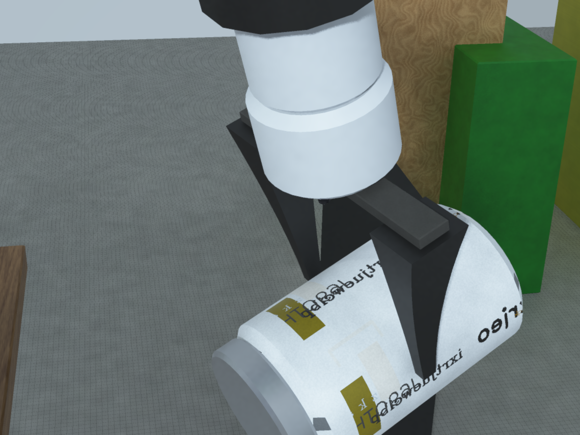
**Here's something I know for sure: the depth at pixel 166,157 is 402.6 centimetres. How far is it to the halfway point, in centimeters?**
201.3 centimetres

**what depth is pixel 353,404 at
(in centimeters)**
47.7 centimetres

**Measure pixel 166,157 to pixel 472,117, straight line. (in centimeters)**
167.6 centimetres

